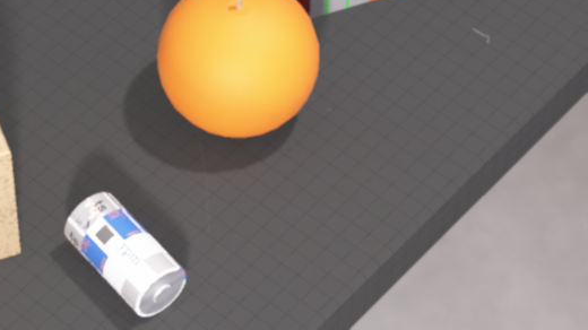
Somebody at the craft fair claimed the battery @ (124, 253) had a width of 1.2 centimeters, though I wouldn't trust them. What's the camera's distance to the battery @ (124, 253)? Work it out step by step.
Actual size: about 2.5 cm
Edge pixels: (102, 275), (146, 233)
Size in the image = sqrt((146 - 102)^2 + (275 - 233)^2) = 61 px
Focal length: about 2450 px
Distance = focal length * actual size / size in the image = 2450 * 2.5 / 61 = 100.4 cm
